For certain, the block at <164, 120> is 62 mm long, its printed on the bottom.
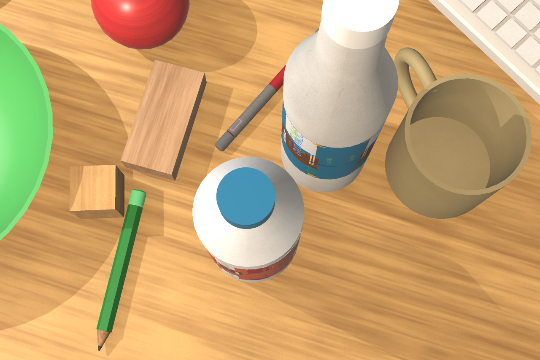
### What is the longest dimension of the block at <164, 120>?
62 mm.

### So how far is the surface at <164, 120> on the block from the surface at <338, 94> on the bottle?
148 mm.

